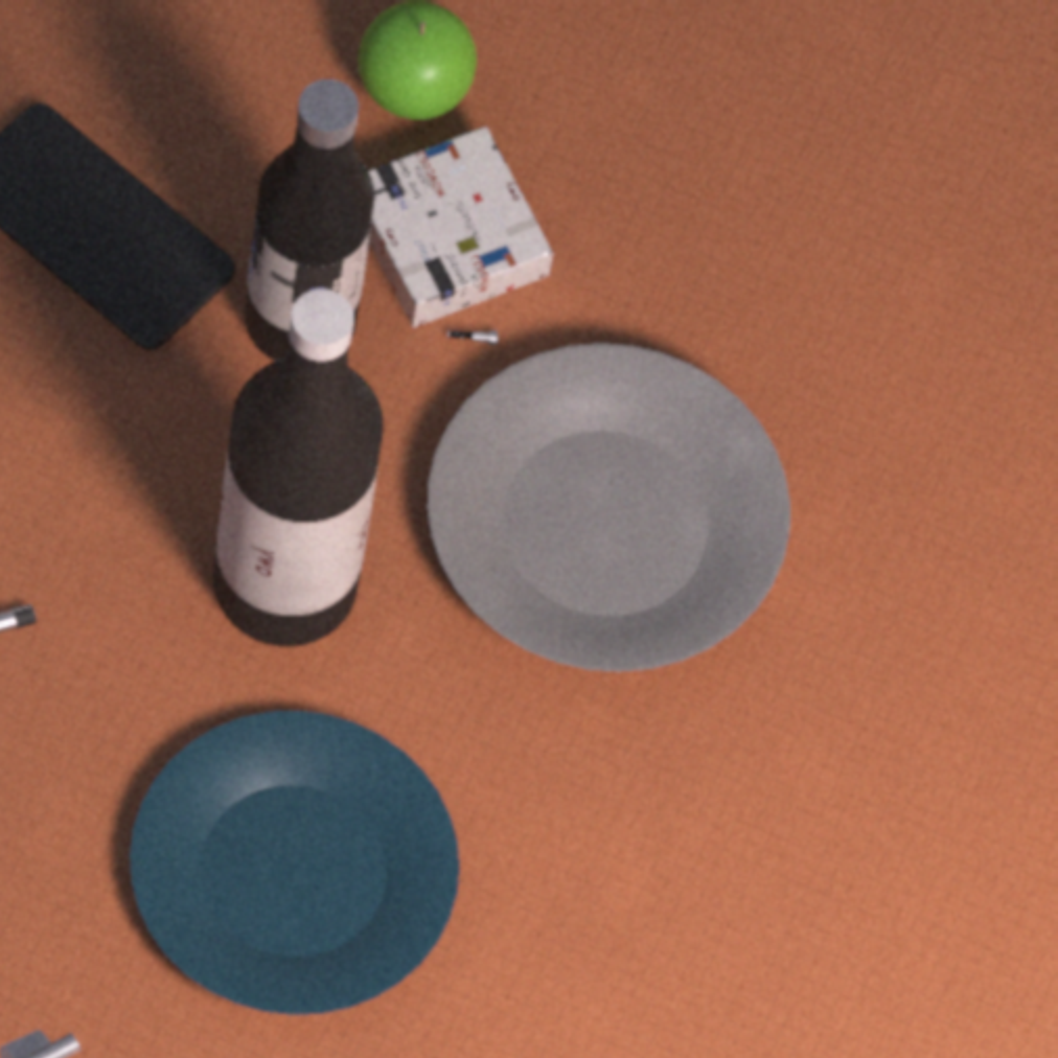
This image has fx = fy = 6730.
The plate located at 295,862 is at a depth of 3.45 metres.
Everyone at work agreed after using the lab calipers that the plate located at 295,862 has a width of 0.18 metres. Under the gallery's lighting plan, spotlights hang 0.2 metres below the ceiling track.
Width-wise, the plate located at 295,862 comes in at 0.18 metres.
